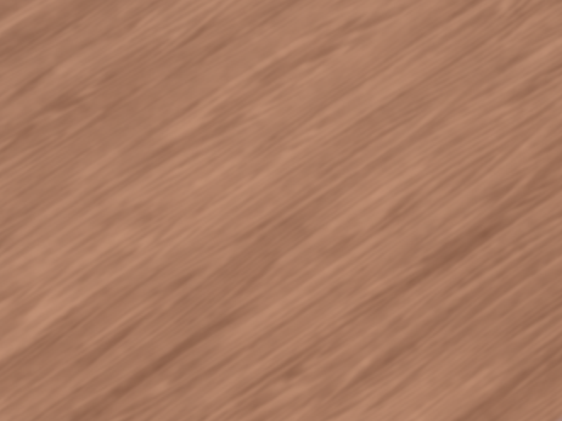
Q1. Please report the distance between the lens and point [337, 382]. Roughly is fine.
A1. 1.4 m.

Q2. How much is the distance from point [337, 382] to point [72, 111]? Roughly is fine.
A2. 0.3 m.

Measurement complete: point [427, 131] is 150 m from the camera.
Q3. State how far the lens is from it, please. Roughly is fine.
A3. That 150 m doesn't fit this picture. I'd estimate 1.6 m.

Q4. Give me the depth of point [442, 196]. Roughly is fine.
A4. 1.5 m.

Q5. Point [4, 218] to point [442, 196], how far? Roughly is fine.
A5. 0.3 m.

